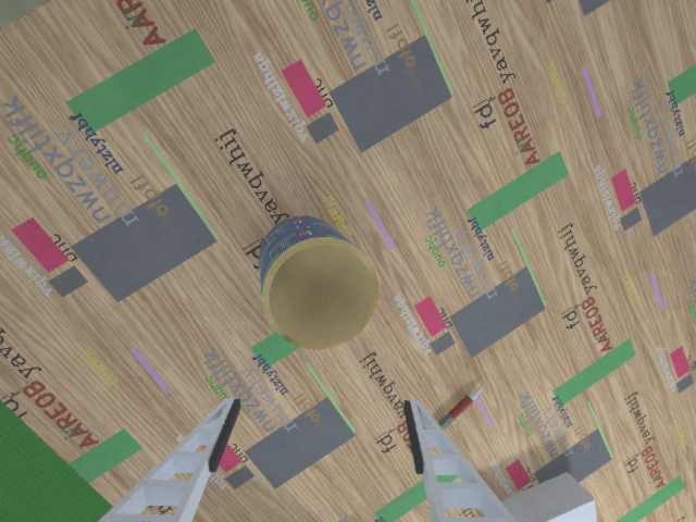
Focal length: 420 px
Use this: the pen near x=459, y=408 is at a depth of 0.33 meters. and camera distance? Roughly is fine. It's 0.33 meters, as stated.
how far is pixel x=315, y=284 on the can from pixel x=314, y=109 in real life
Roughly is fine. I get 0.12 meters.
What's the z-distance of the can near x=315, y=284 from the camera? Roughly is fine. Depth: 0.2 meters.
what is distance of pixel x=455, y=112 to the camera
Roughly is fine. That's 0.28 meters.
